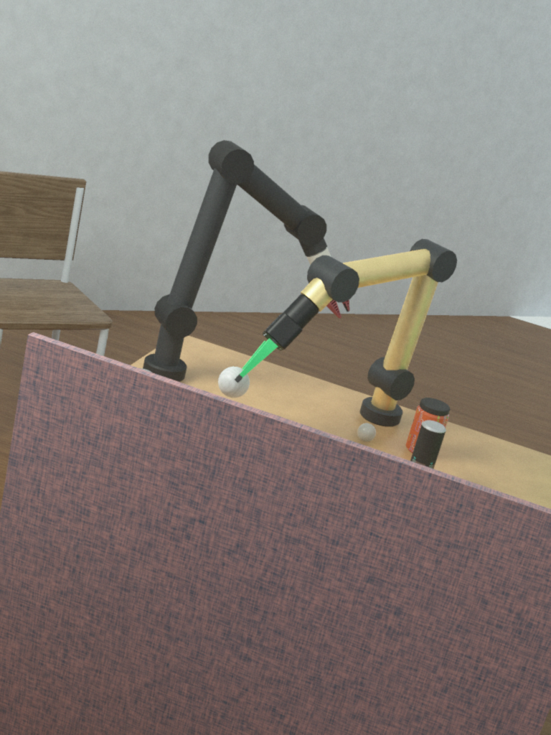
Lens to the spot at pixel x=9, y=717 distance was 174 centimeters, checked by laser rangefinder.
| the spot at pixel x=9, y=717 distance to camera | 174 centimeters |
